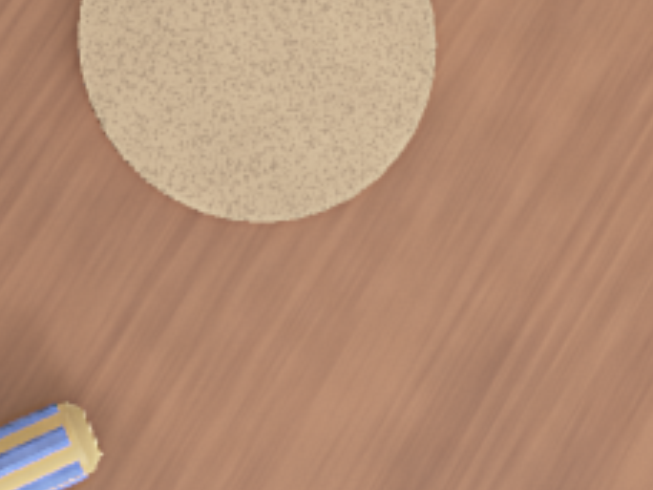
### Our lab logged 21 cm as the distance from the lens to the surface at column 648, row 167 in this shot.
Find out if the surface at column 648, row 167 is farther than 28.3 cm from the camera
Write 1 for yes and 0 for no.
0

